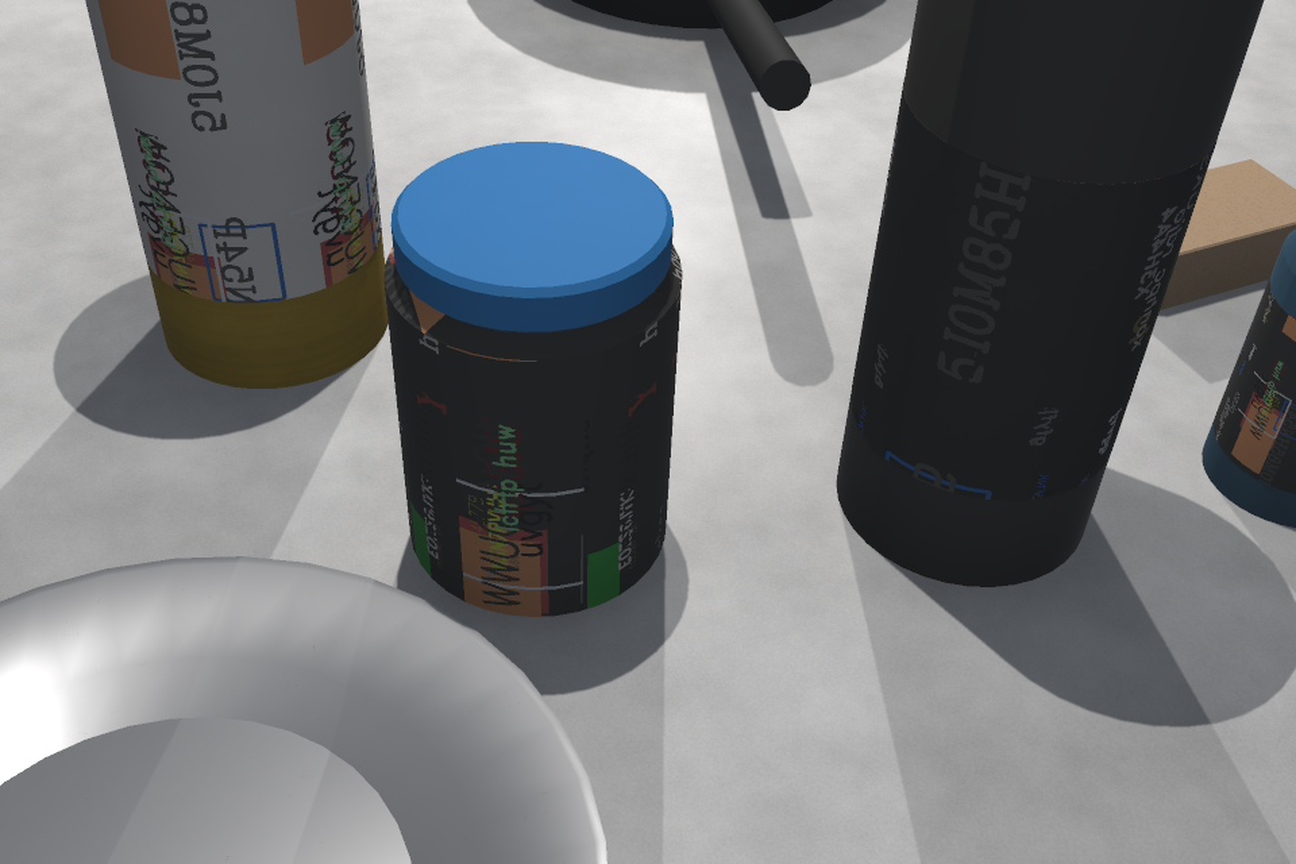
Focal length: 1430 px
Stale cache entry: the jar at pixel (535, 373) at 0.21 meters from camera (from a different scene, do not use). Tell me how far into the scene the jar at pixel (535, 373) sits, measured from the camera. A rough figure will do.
0.38 meters.

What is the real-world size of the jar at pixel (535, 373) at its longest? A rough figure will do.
0.15 meters.

